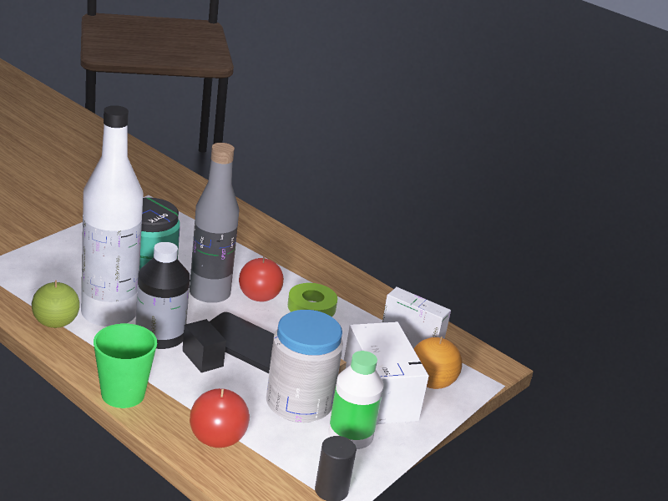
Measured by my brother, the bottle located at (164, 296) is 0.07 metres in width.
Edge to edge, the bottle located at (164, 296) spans 0.07 metres.
